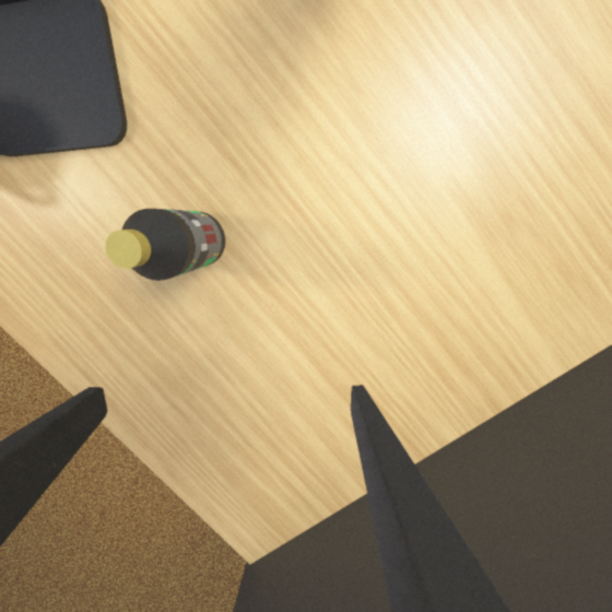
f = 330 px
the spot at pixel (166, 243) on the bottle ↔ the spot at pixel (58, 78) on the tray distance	26.7 centimetres
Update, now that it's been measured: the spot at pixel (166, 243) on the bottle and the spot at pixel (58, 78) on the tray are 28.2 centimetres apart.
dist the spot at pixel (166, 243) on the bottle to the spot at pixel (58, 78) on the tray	28.2 centimetres
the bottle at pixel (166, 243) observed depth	29.9 centimetres
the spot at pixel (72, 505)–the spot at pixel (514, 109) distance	206.1 centimetres
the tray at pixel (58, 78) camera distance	38.7 centimetres
